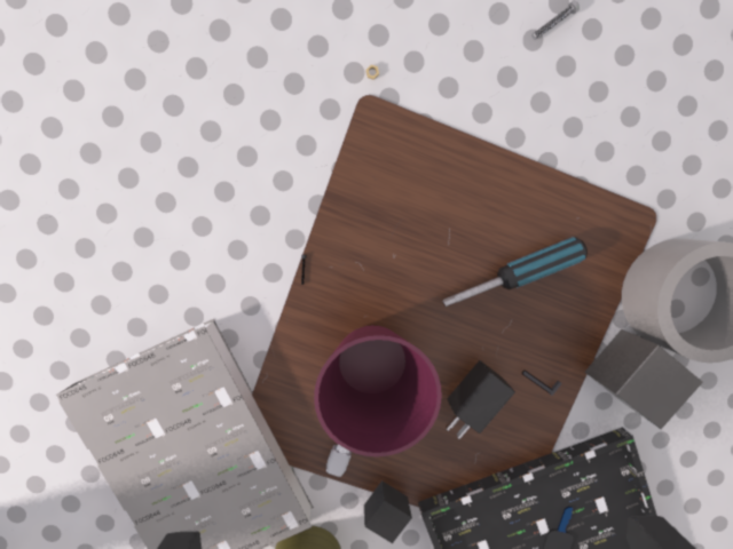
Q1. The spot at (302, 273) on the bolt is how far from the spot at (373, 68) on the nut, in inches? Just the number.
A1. 7

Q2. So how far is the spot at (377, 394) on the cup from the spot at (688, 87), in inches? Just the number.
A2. 14.6

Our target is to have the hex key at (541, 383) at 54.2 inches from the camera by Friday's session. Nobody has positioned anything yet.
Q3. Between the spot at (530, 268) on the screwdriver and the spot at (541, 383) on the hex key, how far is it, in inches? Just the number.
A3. 4.3

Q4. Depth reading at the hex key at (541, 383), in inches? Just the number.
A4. 16.3

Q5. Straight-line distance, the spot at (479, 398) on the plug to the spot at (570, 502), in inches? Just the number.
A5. 6.3

